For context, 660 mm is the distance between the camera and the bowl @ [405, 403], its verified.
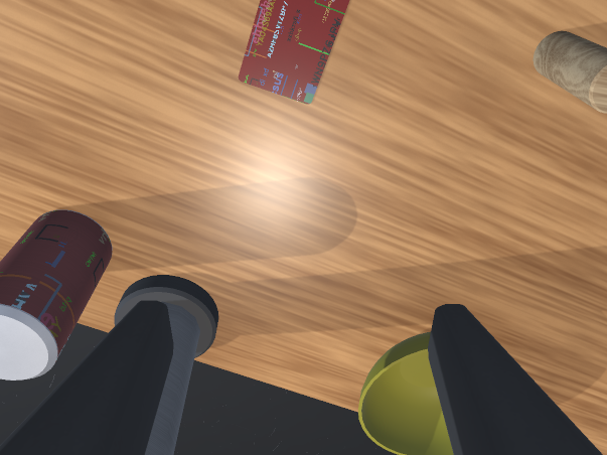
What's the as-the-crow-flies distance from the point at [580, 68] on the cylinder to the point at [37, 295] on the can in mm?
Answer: It comes to 458 mm.
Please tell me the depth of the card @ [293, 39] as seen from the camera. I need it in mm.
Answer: The depth is 433 mm.
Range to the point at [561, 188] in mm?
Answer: Depth: 514 mm.
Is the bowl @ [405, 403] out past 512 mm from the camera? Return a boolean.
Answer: true
